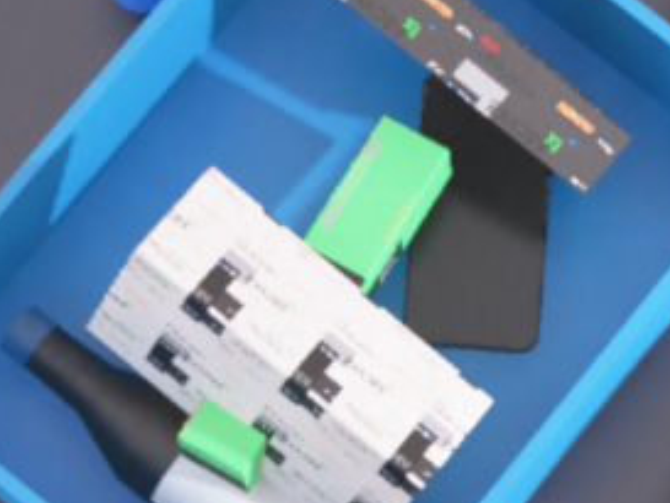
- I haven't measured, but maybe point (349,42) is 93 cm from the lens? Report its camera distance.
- 205 cm
